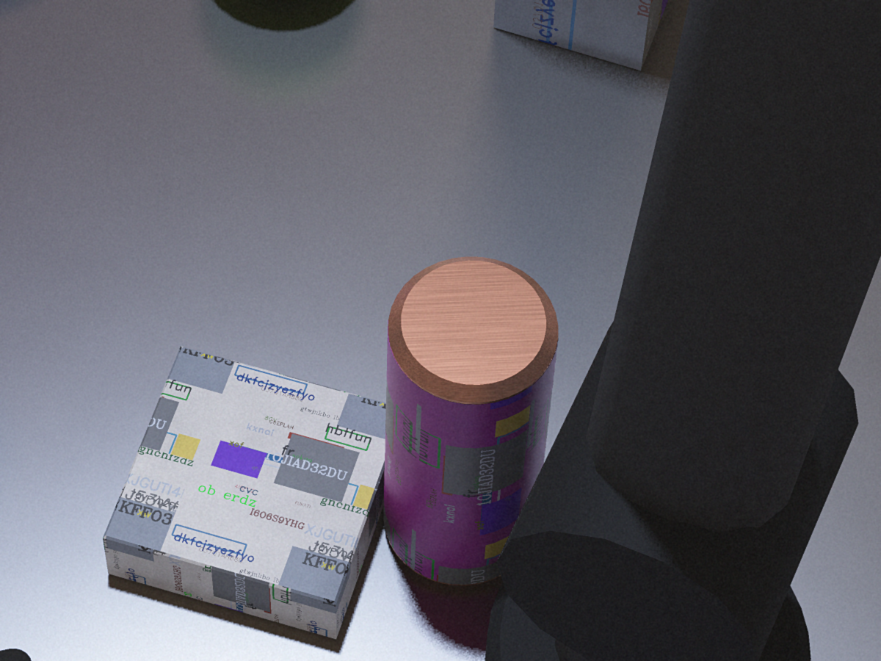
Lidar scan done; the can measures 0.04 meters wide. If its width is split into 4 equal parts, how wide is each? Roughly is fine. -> It works out to 0.01 meters.
